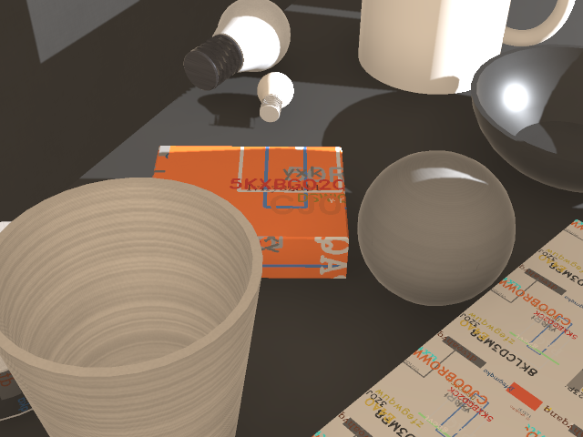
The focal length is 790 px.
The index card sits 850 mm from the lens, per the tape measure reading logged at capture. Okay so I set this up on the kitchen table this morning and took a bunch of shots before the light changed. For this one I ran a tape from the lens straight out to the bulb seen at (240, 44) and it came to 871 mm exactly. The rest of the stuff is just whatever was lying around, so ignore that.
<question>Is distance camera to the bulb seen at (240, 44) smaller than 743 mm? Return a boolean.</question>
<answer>false</answer>
